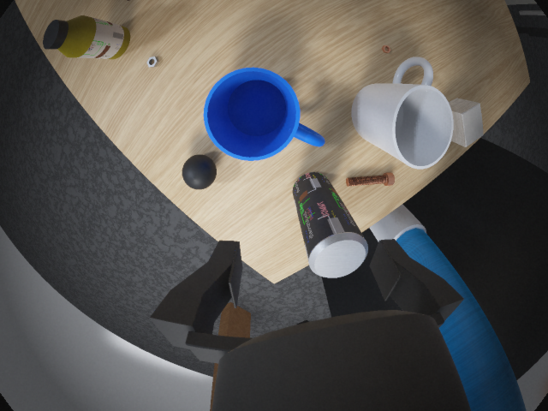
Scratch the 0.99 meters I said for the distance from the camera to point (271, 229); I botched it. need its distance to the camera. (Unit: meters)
0.309

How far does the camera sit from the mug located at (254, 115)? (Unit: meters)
0.221

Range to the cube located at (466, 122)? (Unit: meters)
0.173

